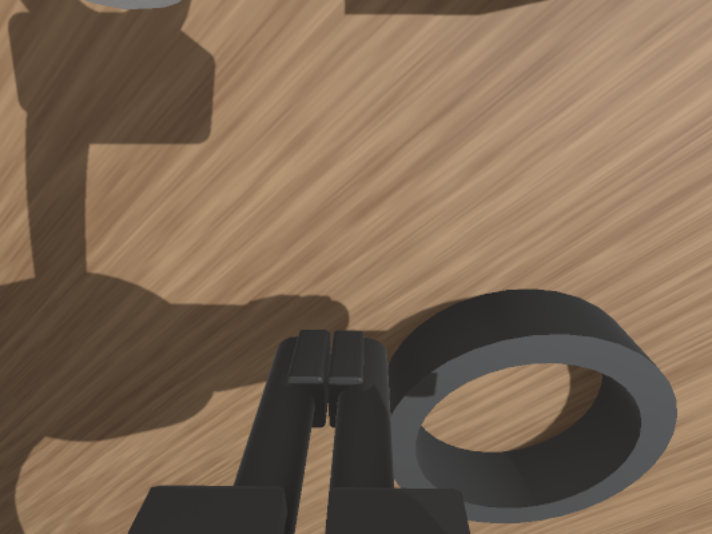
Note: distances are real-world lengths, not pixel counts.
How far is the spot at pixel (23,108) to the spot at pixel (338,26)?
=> I get 8.9 centimetres.
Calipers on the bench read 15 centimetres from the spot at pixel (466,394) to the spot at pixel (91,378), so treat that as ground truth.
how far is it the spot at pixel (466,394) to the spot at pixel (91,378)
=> I get 15 centimetres.
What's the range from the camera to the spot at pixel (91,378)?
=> That's 15.5 centimetres.
